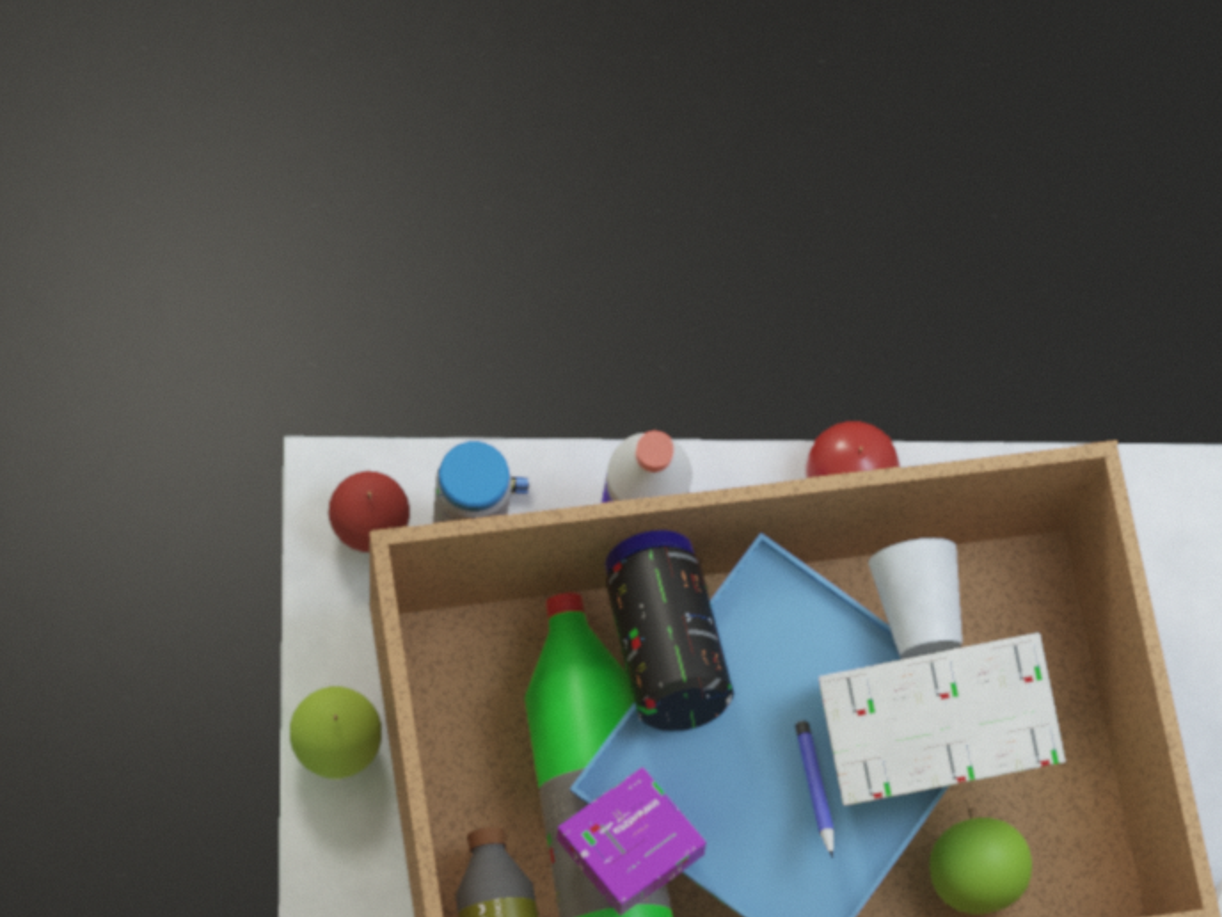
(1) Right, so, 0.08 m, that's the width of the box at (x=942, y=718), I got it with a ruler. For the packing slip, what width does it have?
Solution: 0.08 m
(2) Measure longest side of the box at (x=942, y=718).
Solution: ~0.14 m
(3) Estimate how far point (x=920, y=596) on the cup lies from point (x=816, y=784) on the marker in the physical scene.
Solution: ~0.14 m
